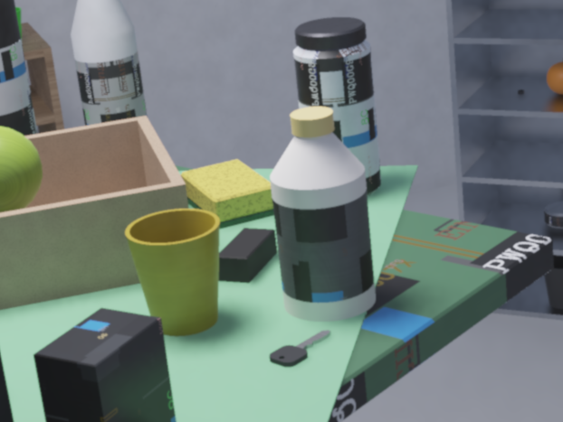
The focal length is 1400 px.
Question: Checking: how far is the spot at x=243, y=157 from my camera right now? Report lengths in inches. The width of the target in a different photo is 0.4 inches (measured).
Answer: 144.2 inches.

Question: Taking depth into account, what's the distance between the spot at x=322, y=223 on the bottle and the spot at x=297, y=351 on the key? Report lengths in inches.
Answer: 3.6 inches.

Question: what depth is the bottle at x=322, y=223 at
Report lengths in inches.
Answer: 38.2 inches.

